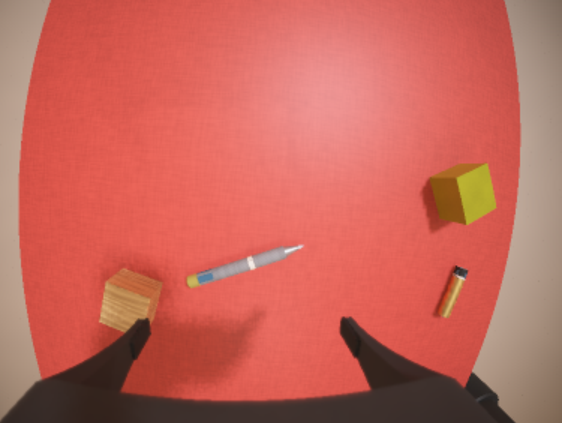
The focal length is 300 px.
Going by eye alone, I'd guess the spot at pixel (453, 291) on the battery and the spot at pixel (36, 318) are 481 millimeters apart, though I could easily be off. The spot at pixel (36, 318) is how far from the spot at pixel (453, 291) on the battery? 413 millimeters.
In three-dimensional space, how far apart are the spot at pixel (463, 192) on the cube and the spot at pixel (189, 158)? 219 millimeters.
